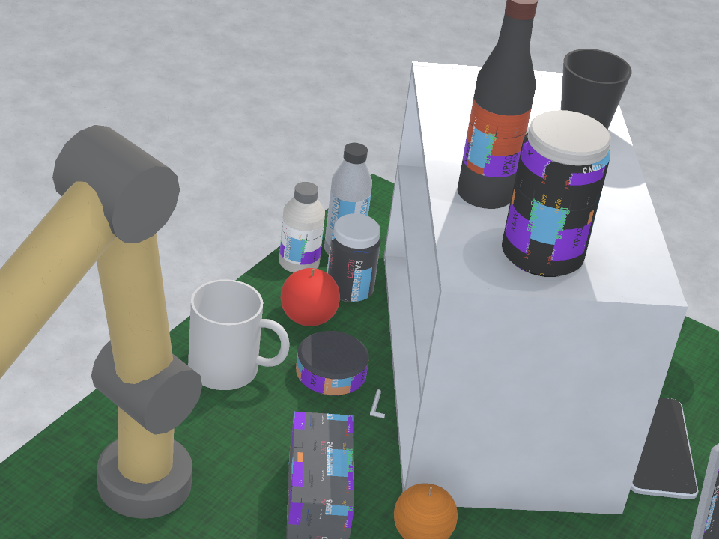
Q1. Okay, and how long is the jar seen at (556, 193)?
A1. 0.5 ft.

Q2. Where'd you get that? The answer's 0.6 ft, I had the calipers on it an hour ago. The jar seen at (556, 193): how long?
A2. 0.6 ft.

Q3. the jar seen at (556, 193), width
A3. 0.3 ft.

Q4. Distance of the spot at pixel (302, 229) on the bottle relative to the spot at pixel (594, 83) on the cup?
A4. 1.6 ft.

